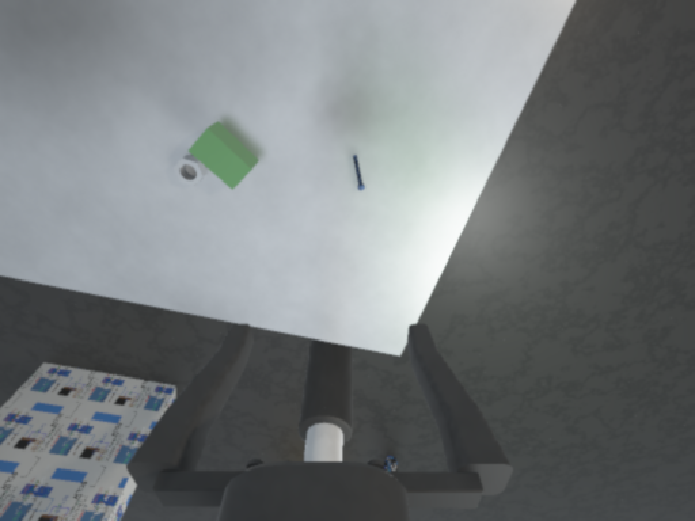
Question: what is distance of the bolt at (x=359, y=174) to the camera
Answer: I'd estimate 14.4 inches.

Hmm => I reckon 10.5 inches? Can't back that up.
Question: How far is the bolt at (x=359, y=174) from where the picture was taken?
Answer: The bolt at (x=359, y=174) sits about 14.4 inches away.

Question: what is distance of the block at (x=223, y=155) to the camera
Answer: The depth is 13.1 inches.

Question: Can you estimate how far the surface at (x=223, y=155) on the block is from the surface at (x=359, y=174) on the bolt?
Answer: Roughly 5.3 inches.

